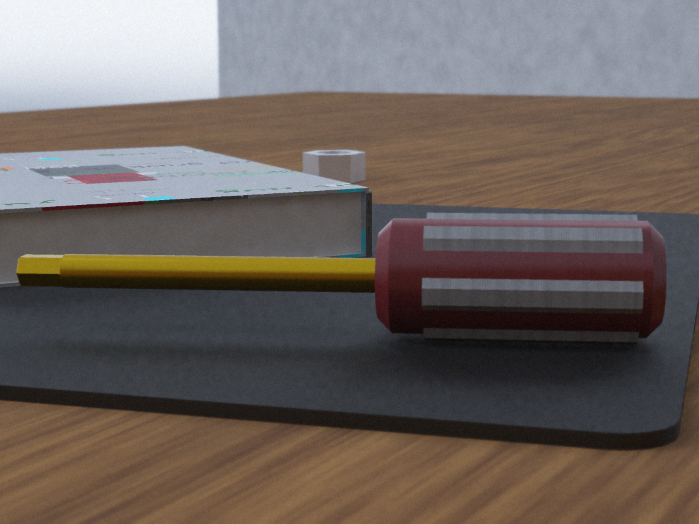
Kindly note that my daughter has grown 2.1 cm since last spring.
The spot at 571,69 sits 377.7 cm from the camera.
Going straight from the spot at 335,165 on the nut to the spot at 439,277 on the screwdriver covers 33.8 cm.
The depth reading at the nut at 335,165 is 59.4 cm.
